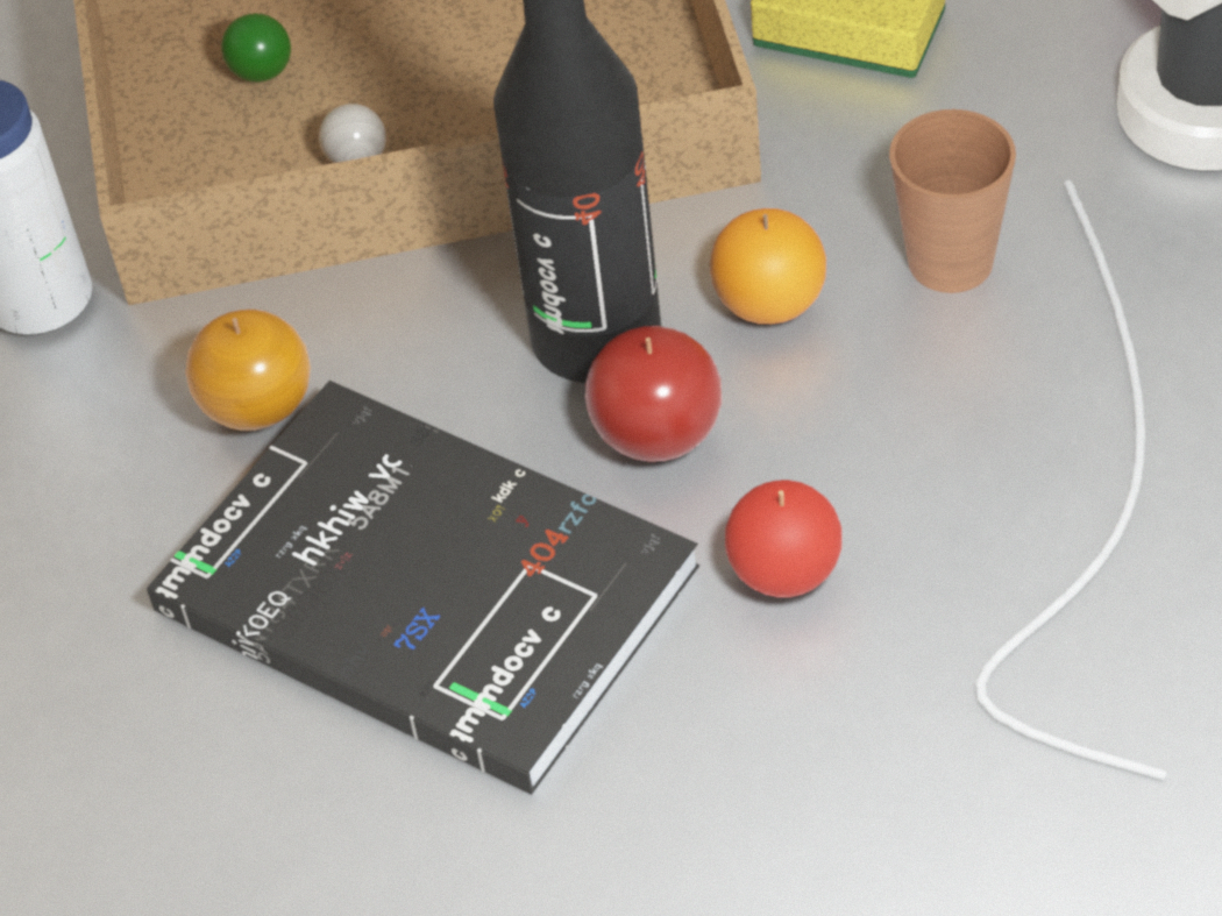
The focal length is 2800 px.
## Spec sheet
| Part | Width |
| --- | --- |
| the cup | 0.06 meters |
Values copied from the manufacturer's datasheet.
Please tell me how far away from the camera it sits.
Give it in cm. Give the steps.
Real size = 6.0 cm (your figure)
Edges: (895, 188), (1004, 211)
Size in the image = √((1004 − 895)² + (211 − 188)²) = 111 px
Distance = focal length × real size / size in the image = 2800 × 6.0 / 111 = 151.4 cm
